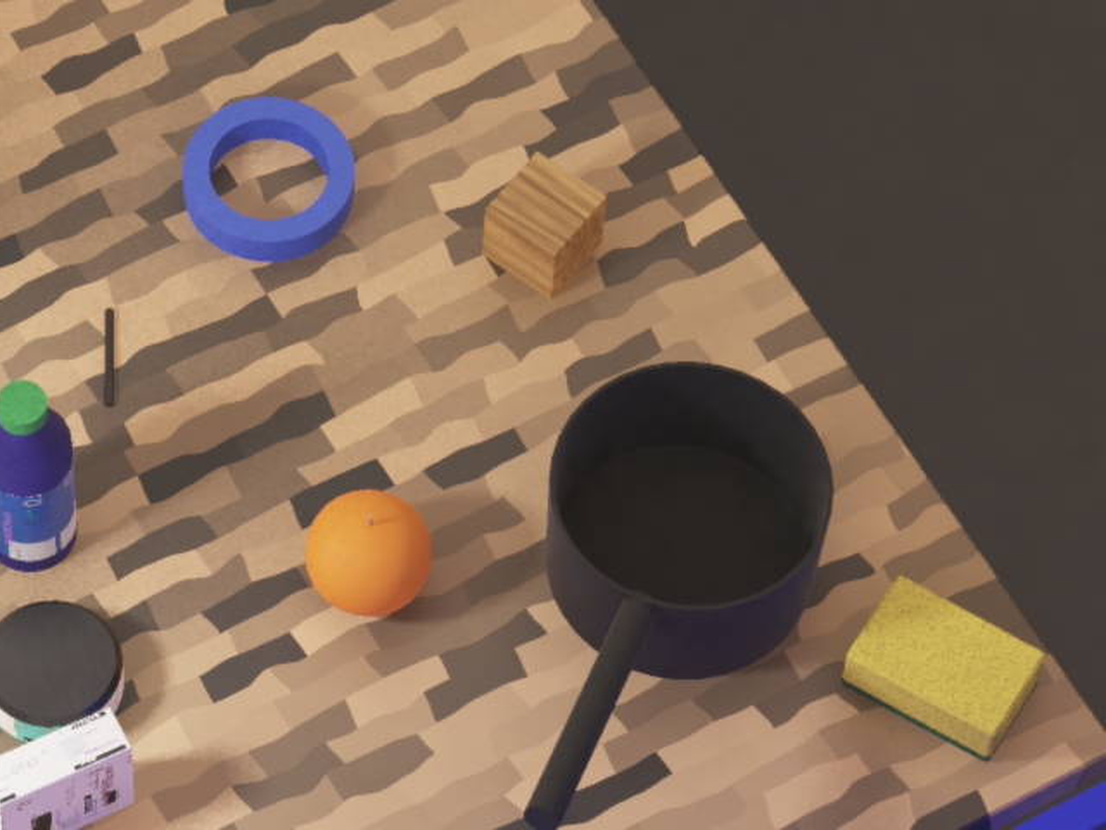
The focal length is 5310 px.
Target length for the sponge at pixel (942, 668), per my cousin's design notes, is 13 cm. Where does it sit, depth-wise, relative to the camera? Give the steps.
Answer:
Physical size ≈ 10.4 cm
Endpoints: (866, 626), (1019, 710)
Size in the image = √((1019 - 866)² + (710 - 626)²) = 175 px
Distance = focal length · physical size / size in the image = 5310 · 10.4 / 175 = 315.6 cm
